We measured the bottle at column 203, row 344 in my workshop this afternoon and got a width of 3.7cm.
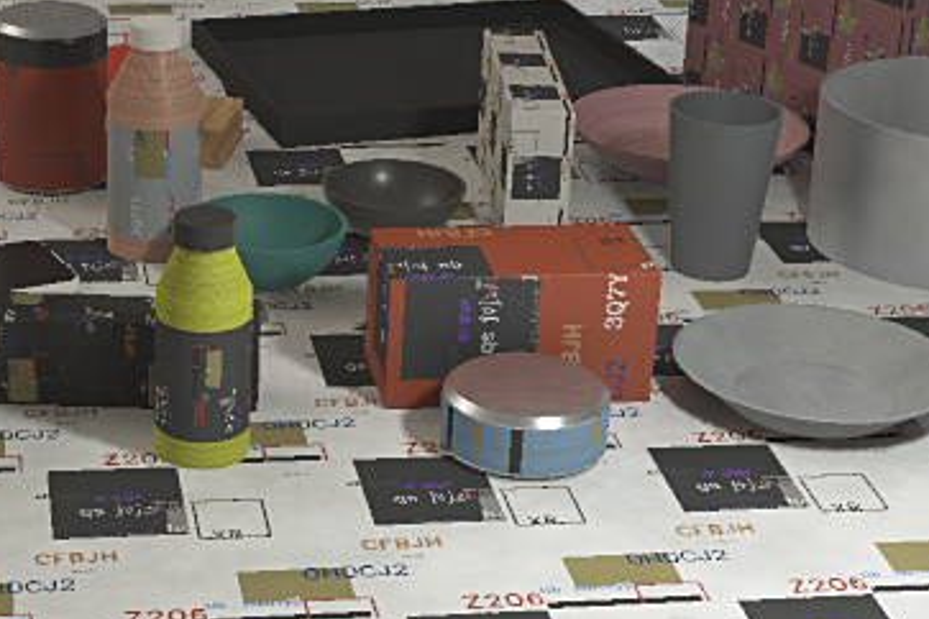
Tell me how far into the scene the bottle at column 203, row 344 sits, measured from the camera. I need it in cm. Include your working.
True size = 3.7 cm (from the question)
Edge pixels: (157, 337), (249, 337)
Size in the image = 249 − 157 = 92 px
Focal length ≈ 2360 px
Distance = focal length × true size / size in the image = 2360 × 3.7 / 92 = 94.9 cm
